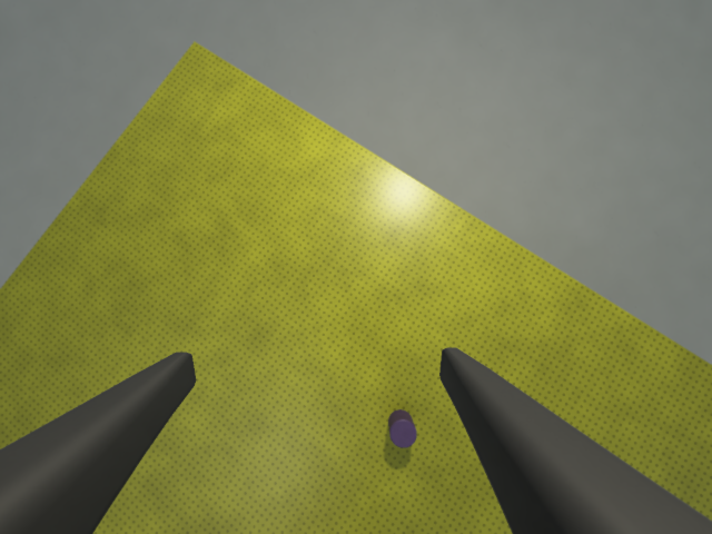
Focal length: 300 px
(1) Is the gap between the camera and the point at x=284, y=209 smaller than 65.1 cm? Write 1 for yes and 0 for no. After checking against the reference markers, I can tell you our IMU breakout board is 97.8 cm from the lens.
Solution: 1.
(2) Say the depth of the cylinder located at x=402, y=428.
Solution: The z-distance from the camera to the cylinder located at x=402, y=428 is 38.5 cm.
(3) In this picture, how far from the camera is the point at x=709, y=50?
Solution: The point at x=709, y=50 is at a depth of 109.8 cm.
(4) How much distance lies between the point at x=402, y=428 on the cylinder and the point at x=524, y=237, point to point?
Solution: Between the point at x=402, y=428 on the cylinder and the point at x=524, y=237, the distance is 91.3 cm.
